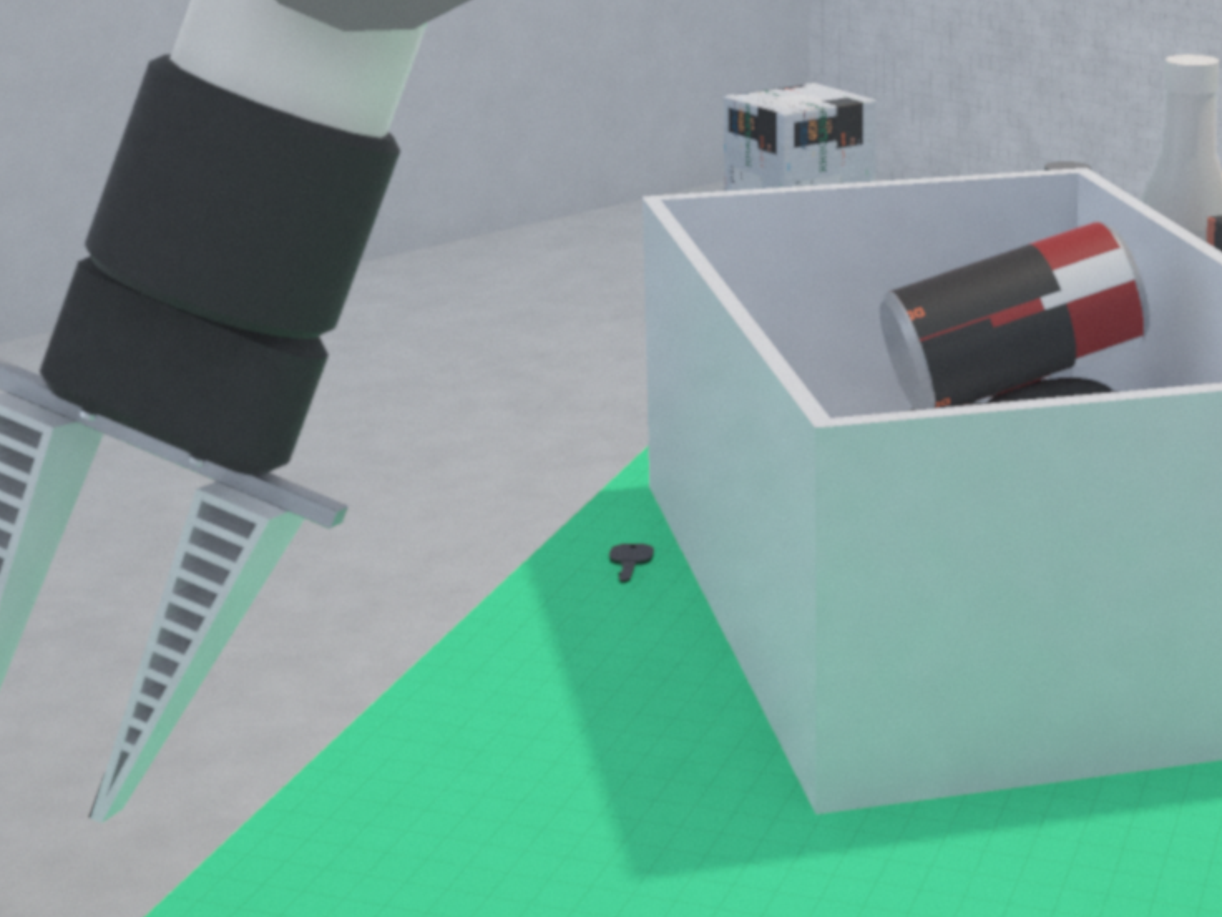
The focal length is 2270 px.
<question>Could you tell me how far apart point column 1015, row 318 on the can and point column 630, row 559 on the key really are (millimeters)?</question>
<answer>That's roughly 247 mm.</answer>
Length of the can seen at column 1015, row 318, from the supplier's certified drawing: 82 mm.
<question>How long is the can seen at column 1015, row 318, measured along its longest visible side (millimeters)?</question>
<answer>82 mm.</answer>
